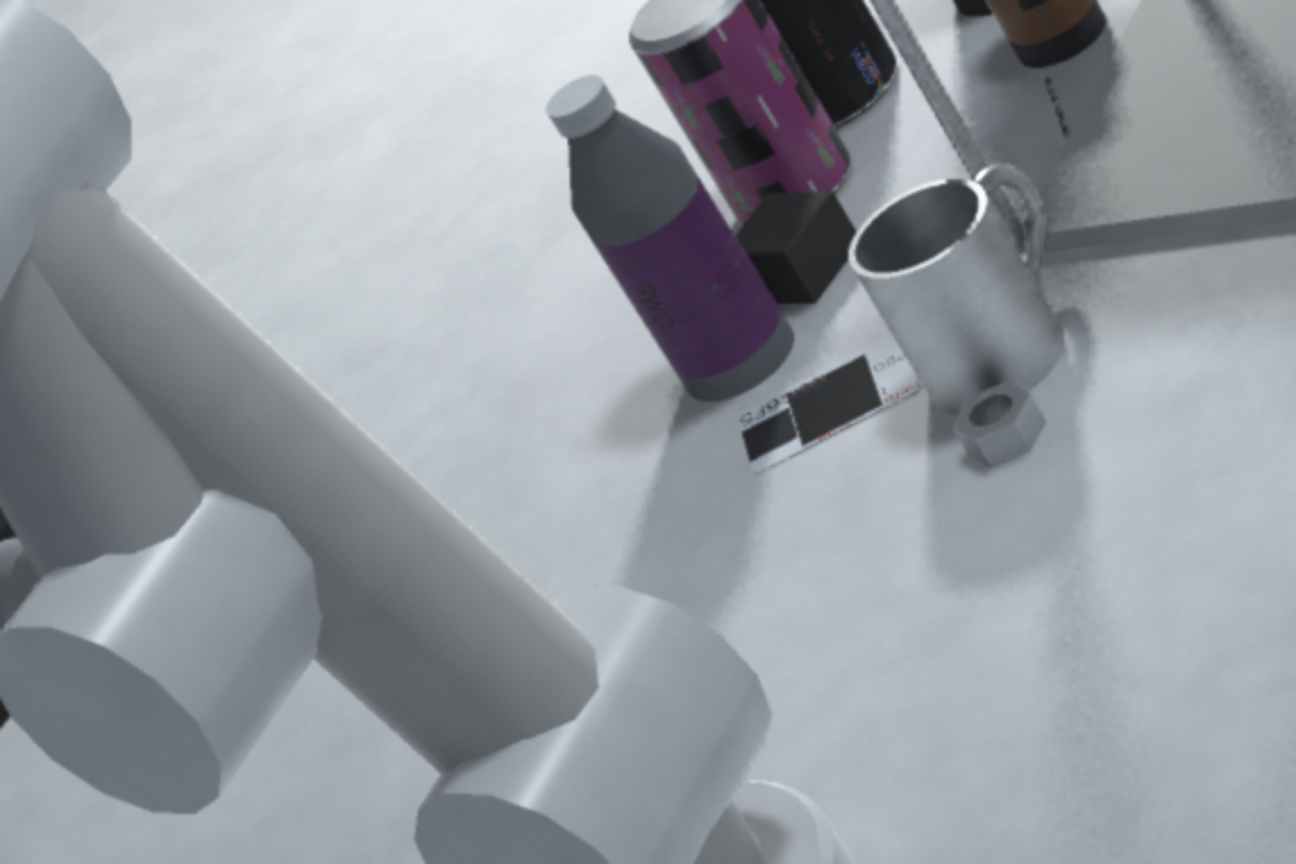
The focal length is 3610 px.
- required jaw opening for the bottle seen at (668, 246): 6 cm
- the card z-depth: 166 cm
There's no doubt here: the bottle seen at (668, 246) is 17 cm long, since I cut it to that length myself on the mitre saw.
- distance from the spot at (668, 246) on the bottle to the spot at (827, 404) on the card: 10 cm
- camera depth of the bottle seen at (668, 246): 164 cm
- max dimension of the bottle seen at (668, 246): 17 cm
